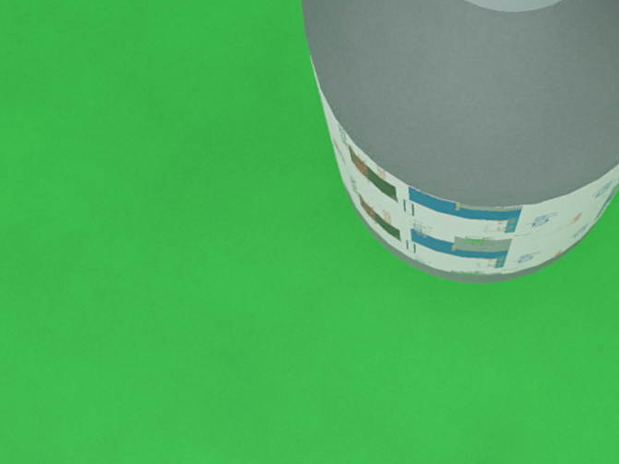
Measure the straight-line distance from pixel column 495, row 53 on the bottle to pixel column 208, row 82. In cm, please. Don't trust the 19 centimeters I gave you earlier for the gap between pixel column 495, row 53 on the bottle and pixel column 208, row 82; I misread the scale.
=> roughly 16.6 centimeters
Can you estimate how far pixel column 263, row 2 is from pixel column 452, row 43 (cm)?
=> roughly 16.4 centimeters
